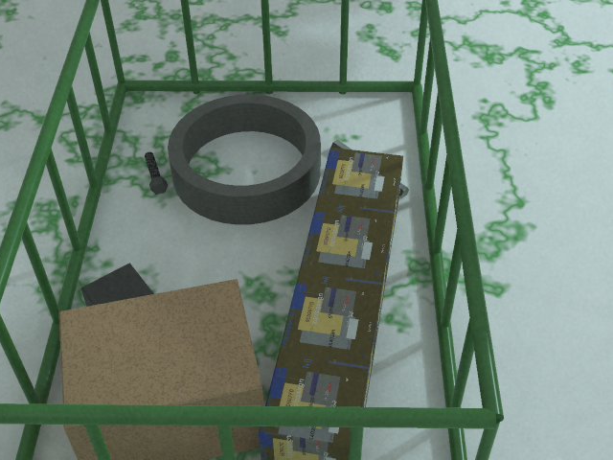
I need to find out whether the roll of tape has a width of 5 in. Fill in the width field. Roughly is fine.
My estimate is 4 in.
